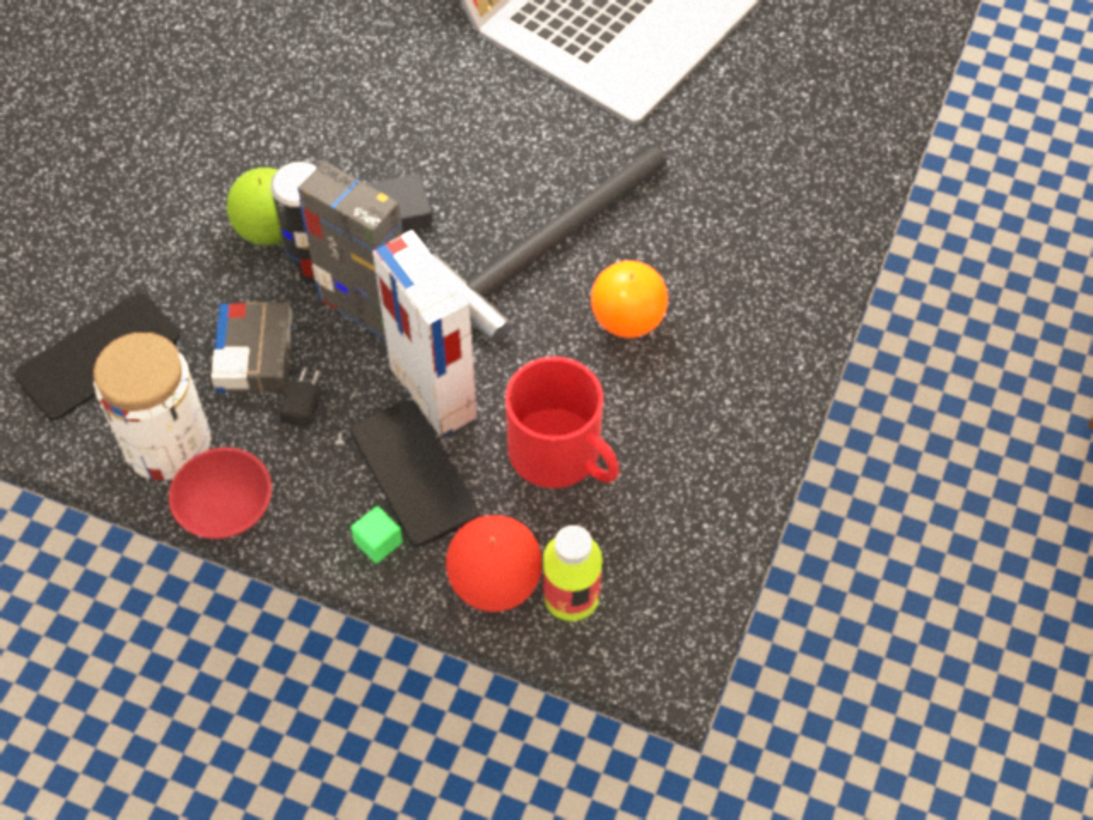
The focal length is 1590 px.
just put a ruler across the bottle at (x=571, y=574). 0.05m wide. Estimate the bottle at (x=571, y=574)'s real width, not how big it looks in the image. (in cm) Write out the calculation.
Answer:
Real size = 5.0 cm (as stated)
No estimate is needed, so the answer is 5.0 cm.
